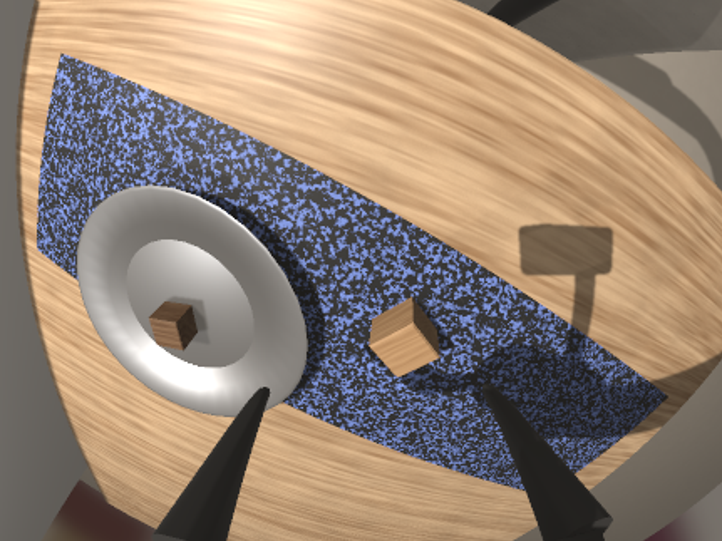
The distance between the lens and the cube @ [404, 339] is 8.9 inches.
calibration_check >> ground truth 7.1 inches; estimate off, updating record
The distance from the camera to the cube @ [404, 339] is 7.1 inches.
